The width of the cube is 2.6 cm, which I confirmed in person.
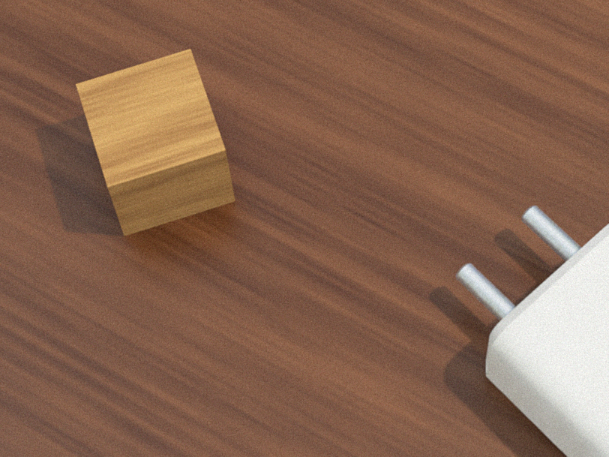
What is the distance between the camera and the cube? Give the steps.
Actual size ~ 2.6 cm (your figure)
Edges: (99, 160), (216, 123)
Apparent size = sqrt((216 - 99)**2 + (160 - 123)**2) = 123 px
Focal length ~ 1760 px
Distance from the camera = focal length * actual size / apparent size = 1760 * 2.6 / 123 = 37.2 cm
